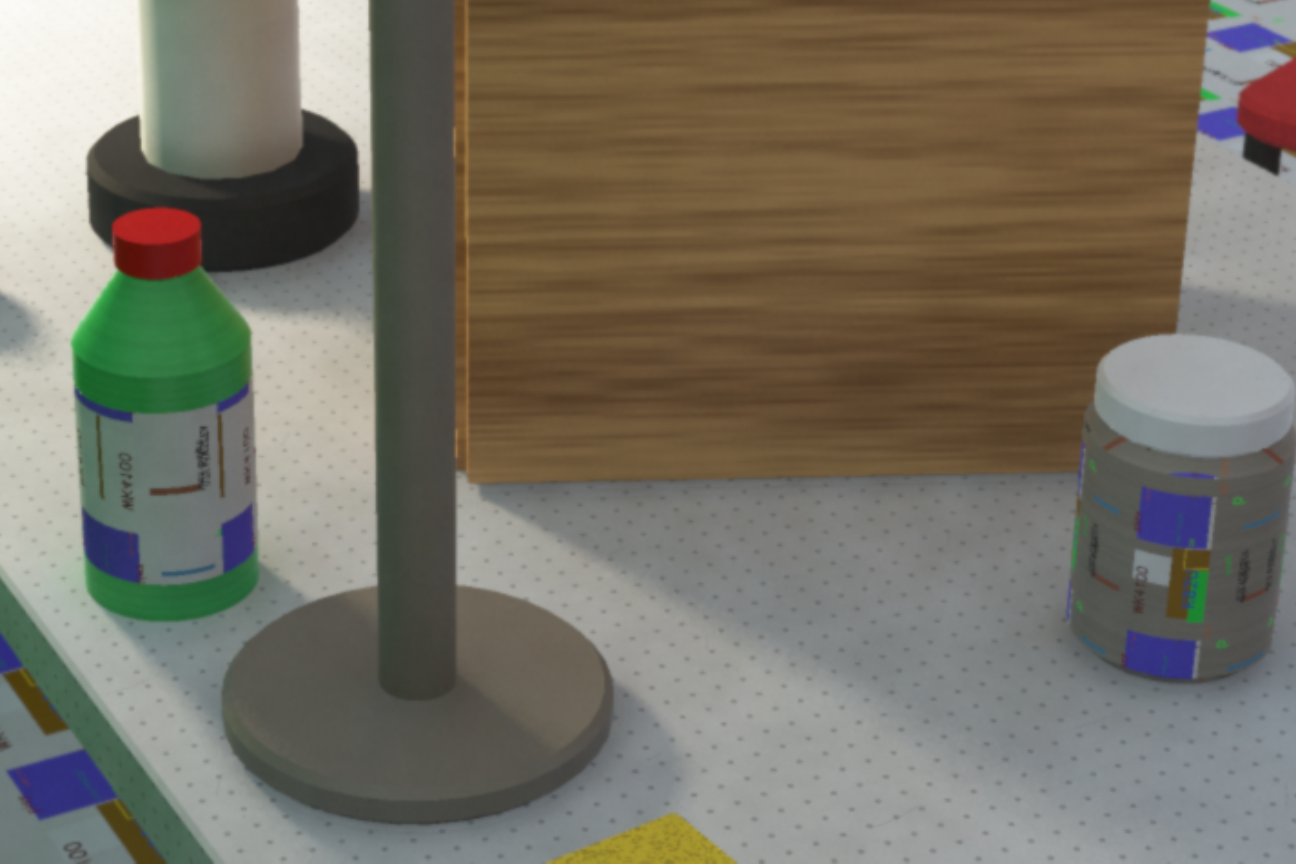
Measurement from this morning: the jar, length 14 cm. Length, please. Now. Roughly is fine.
14 cm.
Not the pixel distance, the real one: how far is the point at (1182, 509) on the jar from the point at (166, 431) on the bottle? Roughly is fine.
41 cm.
